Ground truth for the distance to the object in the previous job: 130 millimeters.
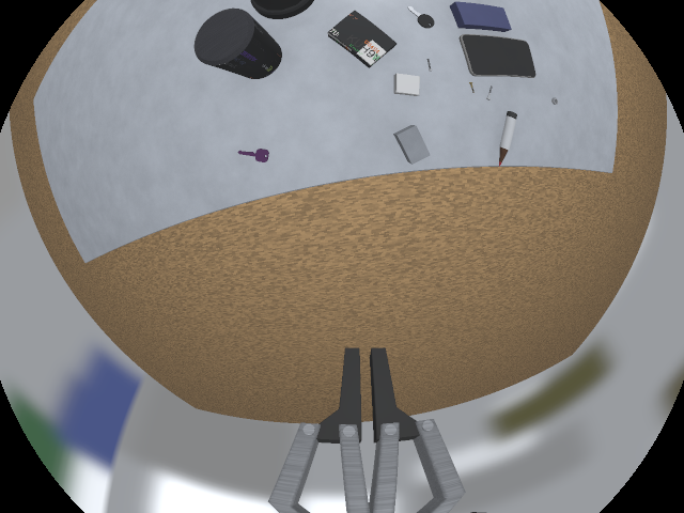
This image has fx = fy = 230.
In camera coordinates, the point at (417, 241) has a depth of 1239 millimeters.
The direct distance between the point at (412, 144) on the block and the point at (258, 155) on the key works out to 221 millimeters.
